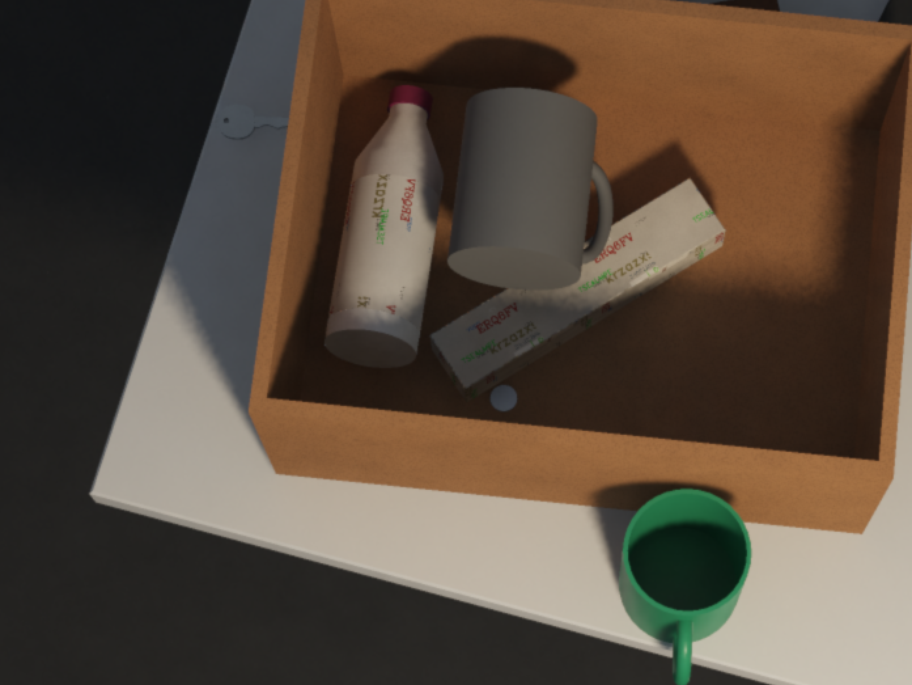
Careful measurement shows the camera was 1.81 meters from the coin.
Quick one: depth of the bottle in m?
That's 1.76 meters.

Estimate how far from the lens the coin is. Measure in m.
According to the information above, 1.81 meters.

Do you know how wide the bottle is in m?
0.06 meters

